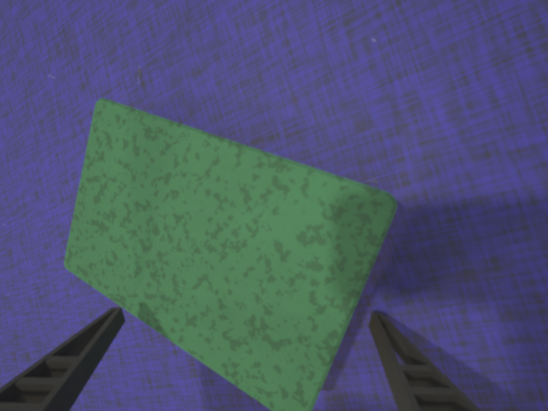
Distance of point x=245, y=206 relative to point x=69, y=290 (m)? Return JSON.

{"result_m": 0.135}

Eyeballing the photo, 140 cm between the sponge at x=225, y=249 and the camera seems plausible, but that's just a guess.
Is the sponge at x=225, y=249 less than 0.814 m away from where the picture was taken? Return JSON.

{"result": true}

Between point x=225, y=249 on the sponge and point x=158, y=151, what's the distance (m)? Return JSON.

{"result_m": 0.041}

